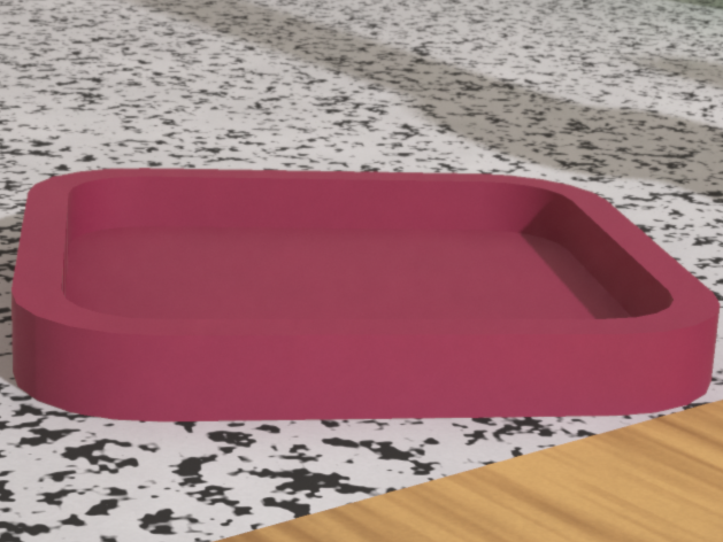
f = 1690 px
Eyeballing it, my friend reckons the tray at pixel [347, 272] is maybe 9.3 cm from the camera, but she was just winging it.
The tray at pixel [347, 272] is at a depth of 31.4 cm.
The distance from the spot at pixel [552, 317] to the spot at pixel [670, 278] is 2.2 cm.
